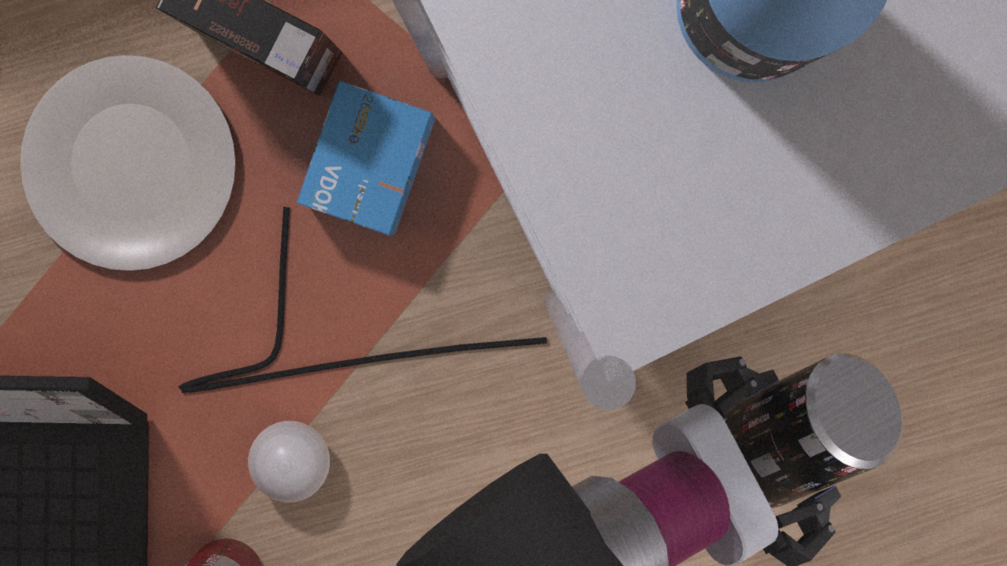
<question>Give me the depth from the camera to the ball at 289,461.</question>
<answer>1.36 m.</answer>
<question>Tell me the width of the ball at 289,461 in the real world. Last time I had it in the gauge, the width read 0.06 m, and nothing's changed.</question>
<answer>0.06 m.</answer>
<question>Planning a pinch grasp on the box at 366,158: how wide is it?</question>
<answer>0.07 m.</answer>
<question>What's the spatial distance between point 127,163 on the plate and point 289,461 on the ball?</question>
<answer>0.27 m.</answer>
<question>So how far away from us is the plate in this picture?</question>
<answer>1.53 m.</answer>
